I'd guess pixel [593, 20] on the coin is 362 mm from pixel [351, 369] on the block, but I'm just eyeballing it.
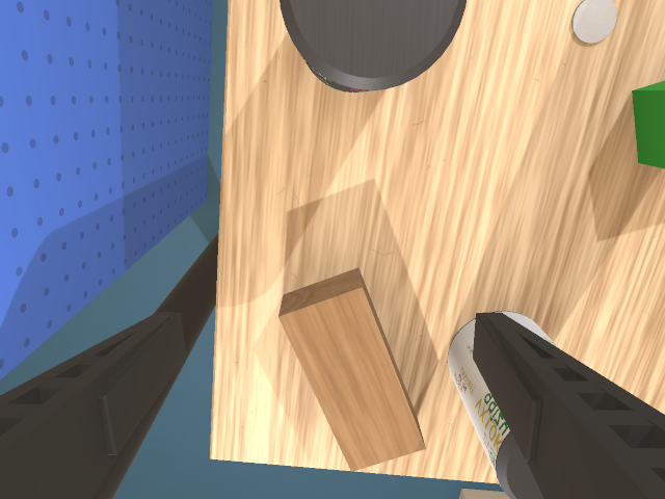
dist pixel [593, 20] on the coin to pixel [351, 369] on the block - 261 mm
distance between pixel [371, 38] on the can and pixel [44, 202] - 462 mm
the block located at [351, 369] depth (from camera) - 303 mm
